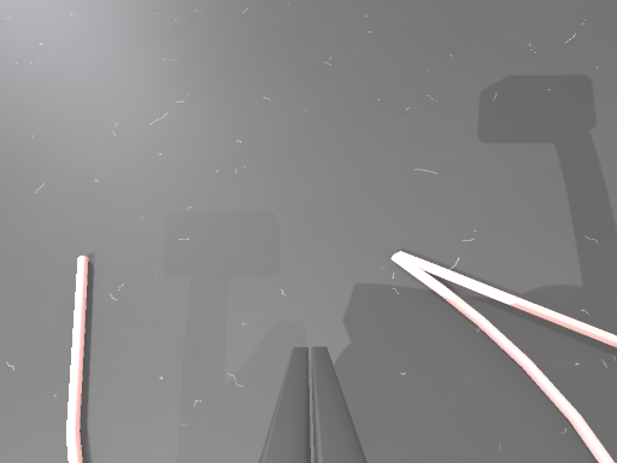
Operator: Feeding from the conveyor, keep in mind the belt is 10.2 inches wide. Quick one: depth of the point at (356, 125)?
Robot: 8.2 inches
